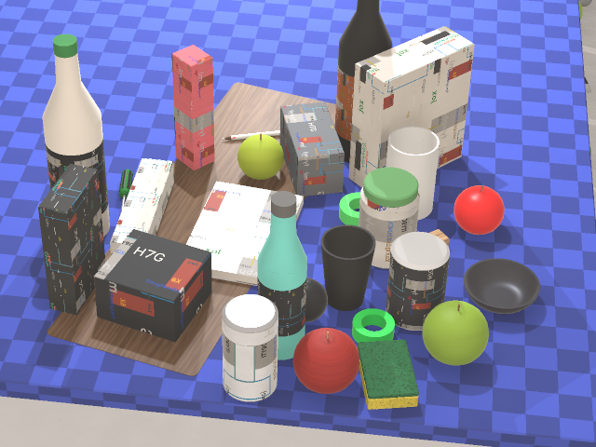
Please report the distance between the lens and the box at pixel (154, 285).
1.75 metres
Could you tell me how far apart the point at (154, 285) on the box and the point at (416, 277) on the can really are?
0.33 metres
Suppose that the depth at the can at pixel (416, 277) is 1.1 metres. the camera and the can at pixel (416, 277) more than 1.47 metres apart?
no
